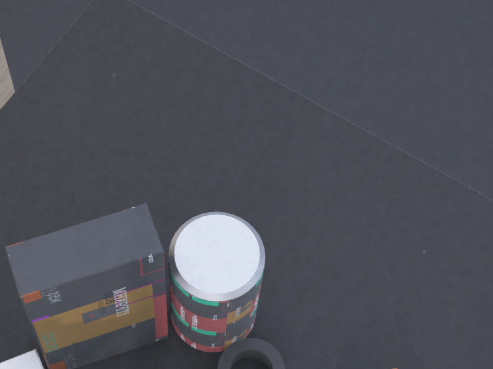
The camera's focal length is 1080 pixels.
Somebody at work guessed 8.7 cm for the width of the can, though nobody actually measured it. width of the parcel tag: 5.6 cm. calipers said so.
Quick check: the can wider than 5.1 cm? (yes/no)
Yes.
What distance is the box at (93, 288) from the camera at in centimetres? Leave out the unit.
68.8
